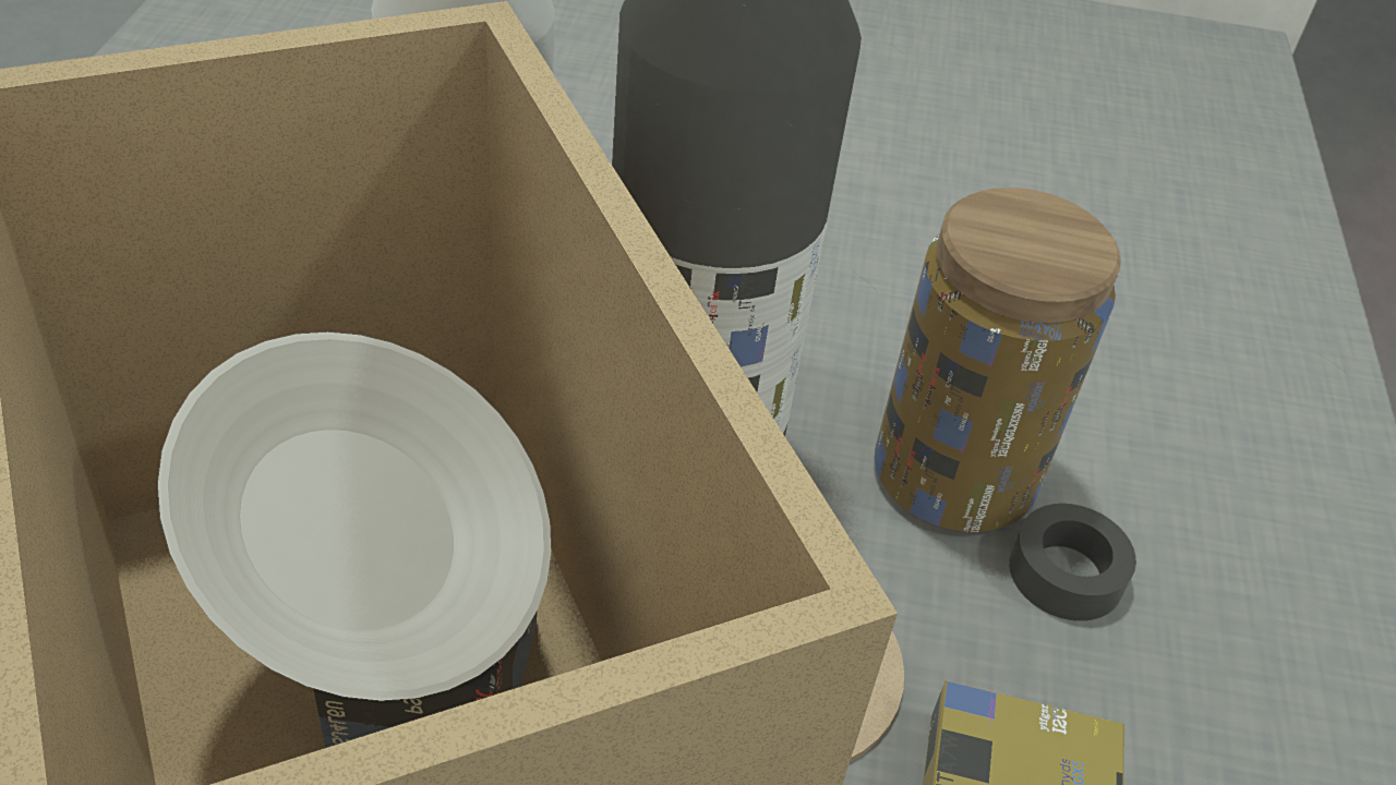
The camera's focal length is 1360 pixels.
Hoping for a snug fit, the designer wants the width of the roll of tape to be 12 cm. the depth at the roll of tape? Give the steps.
Actual size ≈ 5.1 cm
Edge pixels: (1017, 534), (1124, 588)
Size in the image = √((1124 - 1017)² + (588 - 534)²) = 120 px
Distance from the camera = focal length · actual size / size in the image = 1360 · 5.1 / 120 = 57.8 cm
